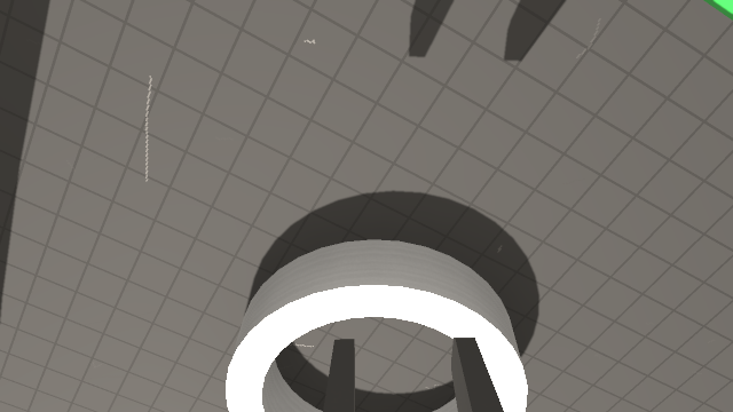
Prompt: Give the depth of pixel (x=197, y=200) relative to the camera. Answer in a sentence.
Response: It's roughly 190 millimeters from the lens.

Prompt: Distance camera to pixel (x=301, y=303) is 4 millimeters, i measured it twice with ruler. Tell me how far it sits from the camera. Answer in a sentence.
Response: Roughly 179 millimeters. The 4 millimeters figure must have the wrong number or unit.

